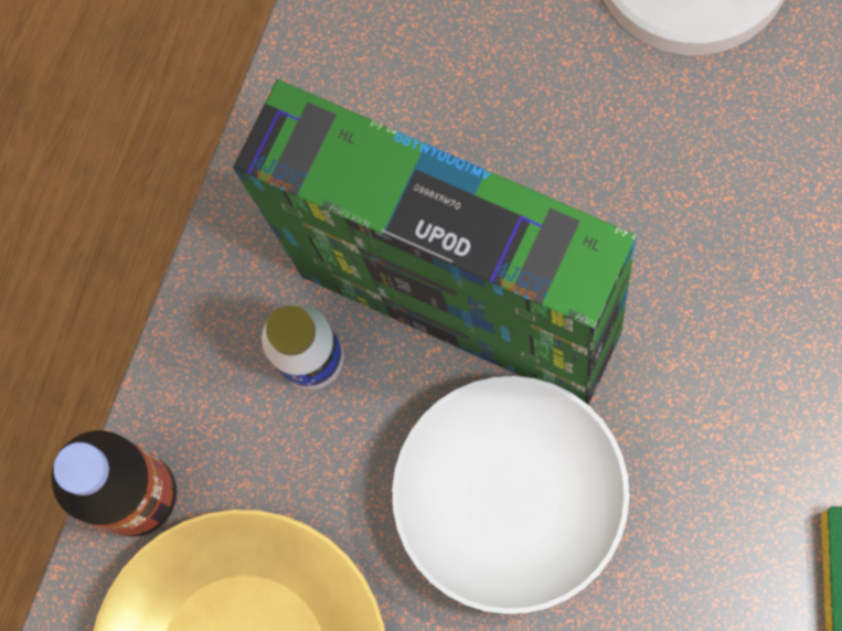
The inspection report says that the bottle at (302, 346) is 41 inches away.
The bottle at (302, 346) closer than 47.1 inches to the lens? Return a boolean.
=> True
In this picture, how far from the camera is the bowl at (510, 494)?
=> 43.5 inches.
